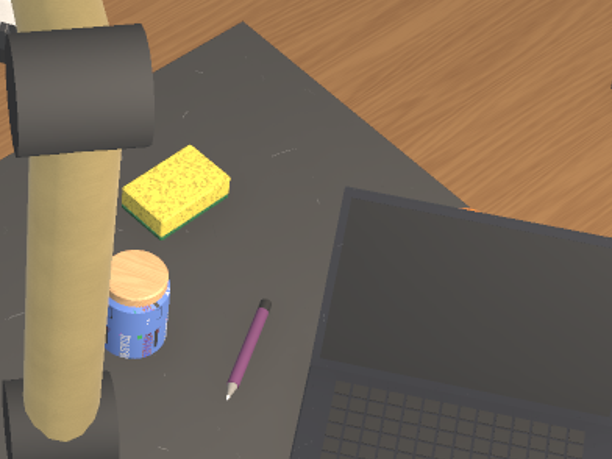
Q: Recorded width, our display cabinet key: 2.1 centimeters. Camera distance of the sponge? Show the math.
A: Physical span ~ 7.5 cm
Edge pixels: (158, 165), (193, 219)
Apparent span = sqrt((193 - 158)**2 + (219 - 165)**2) = 64 px
Focal length ~ 2060 px
Distance = focal length * physical span / apparent span = 2060 * 7.5 / 64 = 241.4 cm
